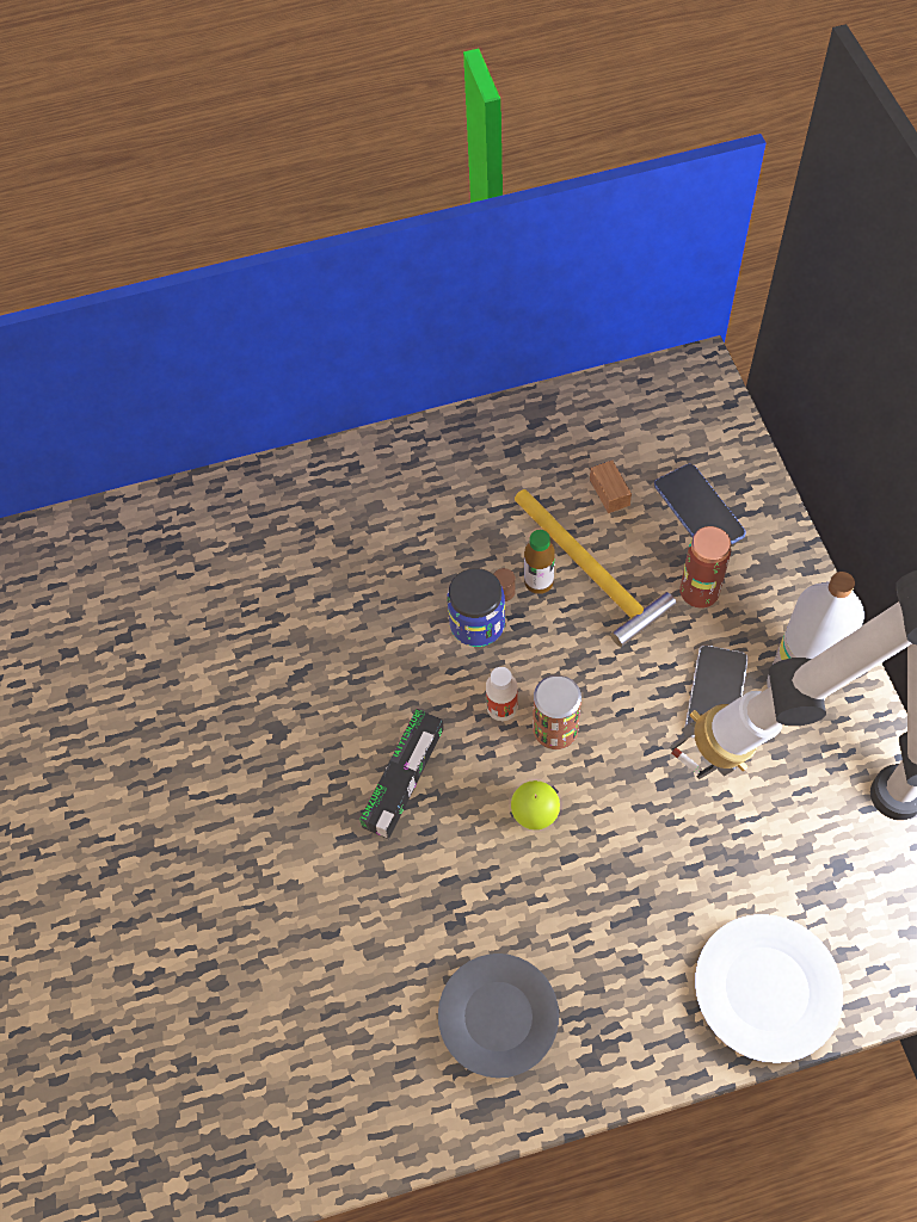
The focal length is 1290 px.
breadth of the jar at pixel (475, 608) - 0.3 ft
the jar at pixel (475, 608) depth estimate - 6.2 ft
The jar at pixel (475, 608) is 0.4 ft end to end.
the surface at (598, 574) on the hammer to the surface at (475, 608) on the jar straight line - 0.8 ft
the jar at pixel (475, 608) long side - 0.4 ft
